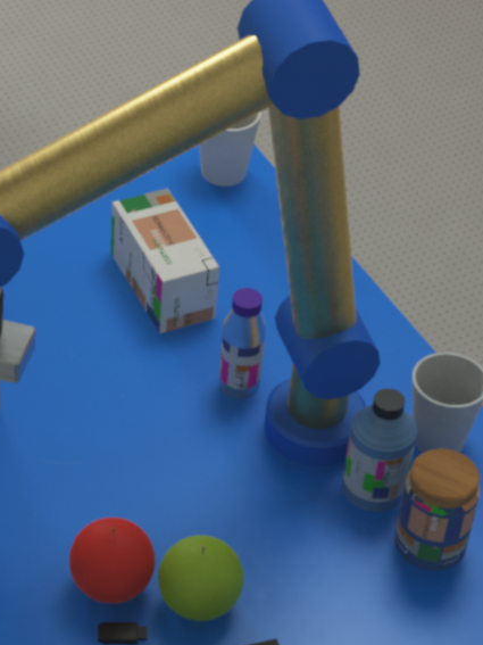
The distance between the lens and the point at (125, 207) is 2.05 m.
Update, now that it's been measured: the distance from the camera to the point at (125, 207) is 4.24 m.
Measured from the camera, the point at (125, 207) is 4.24 m away.
